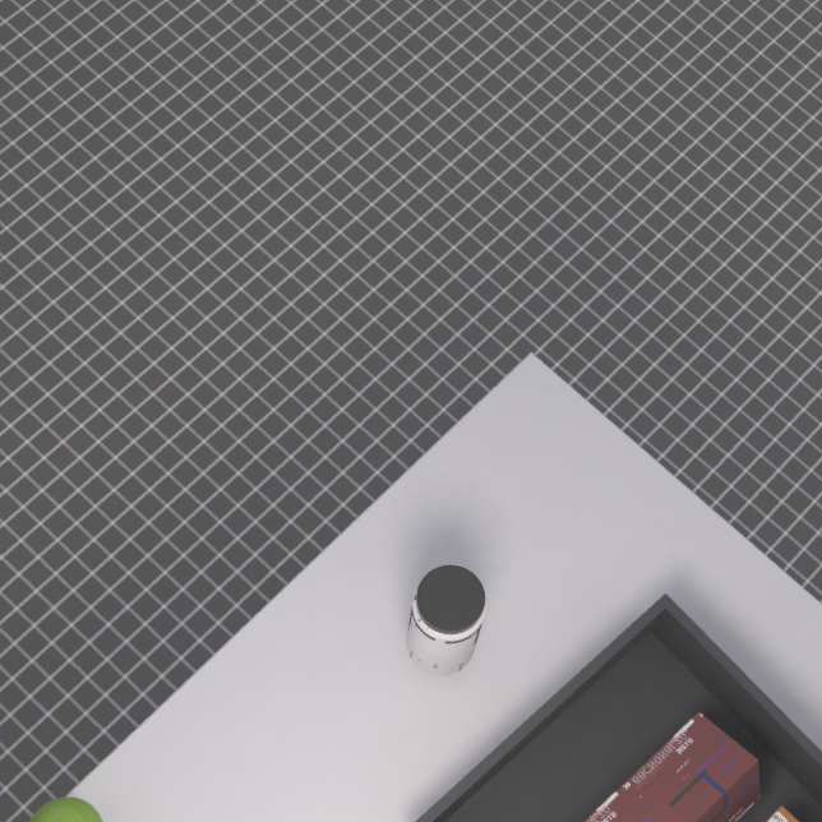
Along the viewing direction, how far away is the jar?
4.7 feet
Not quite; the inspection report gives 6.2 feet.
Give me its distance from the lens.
6.2 feet
